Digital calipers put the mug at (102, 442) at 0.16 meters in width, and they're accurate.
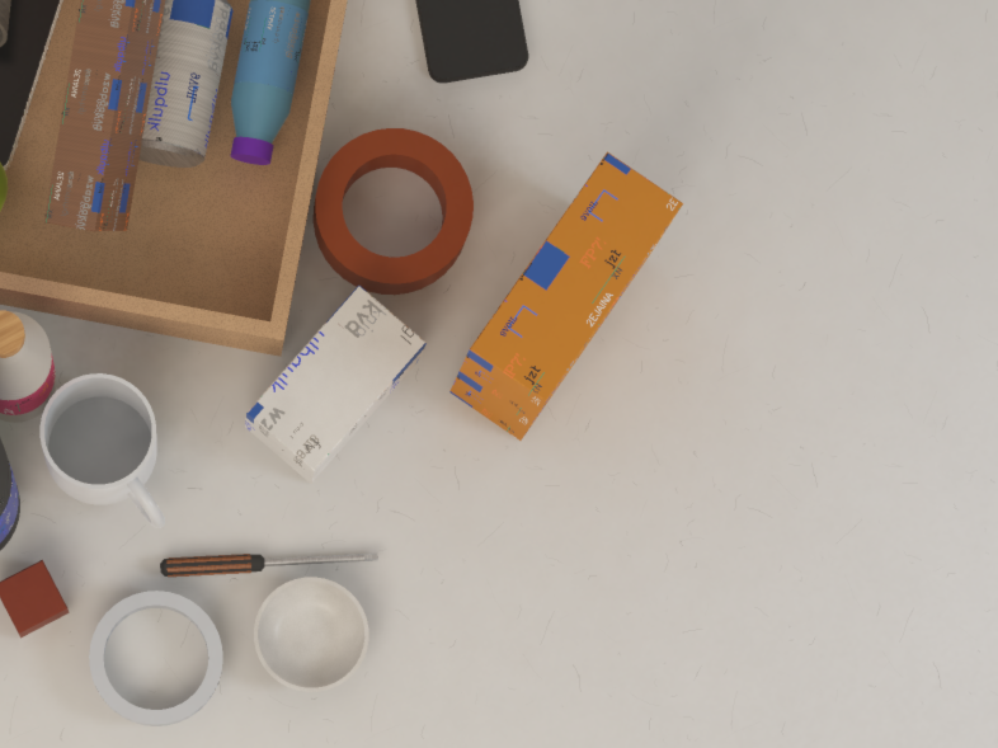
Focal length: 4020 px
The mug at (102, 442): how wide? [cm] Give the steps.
True size ≈ 16.0 cm (given)
There's nothing to calculate: the width is 16.0 cm.
